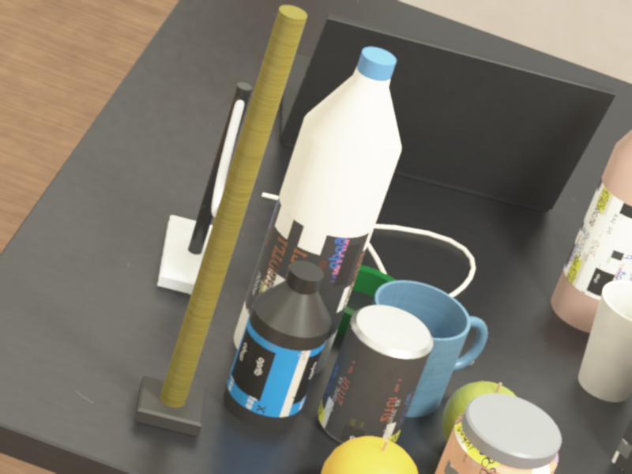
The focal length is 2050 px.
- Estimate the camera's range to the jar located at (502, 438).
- 1.65 m
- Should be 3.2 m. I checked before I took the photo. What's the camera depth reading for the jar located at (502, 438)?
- 3.2 m
